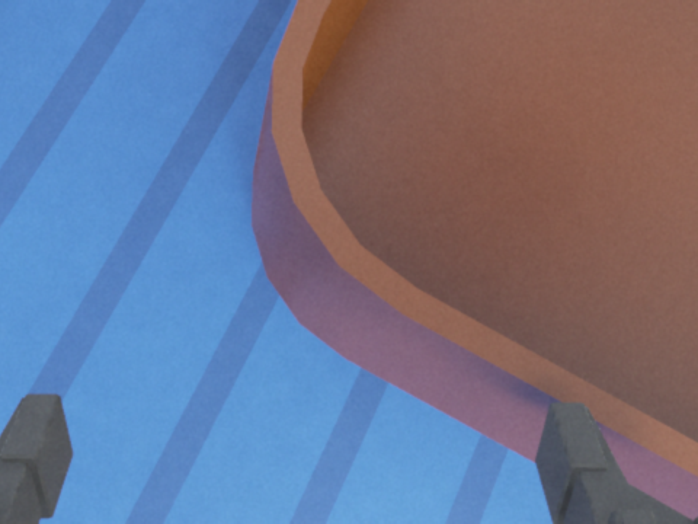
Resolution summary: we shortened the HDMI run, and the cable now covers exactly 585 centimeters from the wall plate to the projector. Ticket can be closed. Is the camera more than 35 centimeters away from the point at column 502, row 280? No
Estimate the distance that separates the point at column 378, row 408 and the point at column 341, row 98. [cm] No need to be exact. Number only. 9
